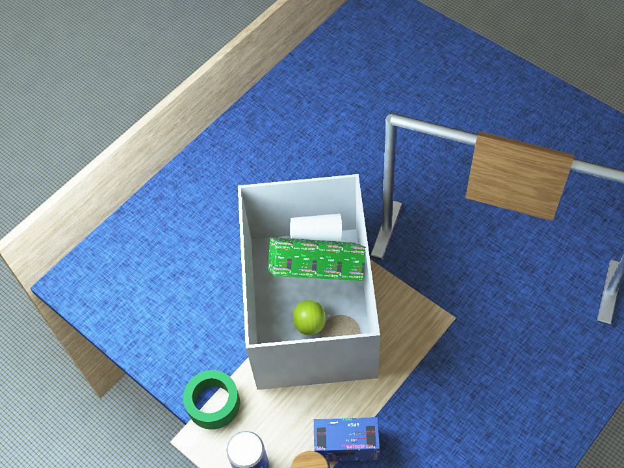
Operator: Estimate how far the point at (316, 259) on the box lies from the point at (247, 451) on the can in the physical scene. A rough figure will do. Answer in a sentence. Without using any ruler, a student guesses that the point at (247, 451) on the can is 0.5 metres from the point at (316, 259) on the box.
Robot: The direct distance between the point at (247, 451) on the can and the point at (316, 259) on the box works out to 0.4 metres.
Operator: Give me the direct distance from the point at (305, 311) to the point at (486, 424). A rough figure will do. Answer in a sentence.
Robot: The vector from the point at (305, 311) to the point at (486, 424) has a length of 0.4 metres.
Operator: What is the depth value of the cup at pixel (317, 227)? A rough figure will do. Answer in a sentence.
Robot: The camera sees the cup at pixel (317, 227) at a depth of 1.9 metres.
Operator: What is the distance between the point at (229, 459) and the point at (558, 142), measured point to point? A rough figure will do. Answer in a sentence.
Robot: From the point at (229, 459) to the point at (558, 142) it is 1.1 metres.
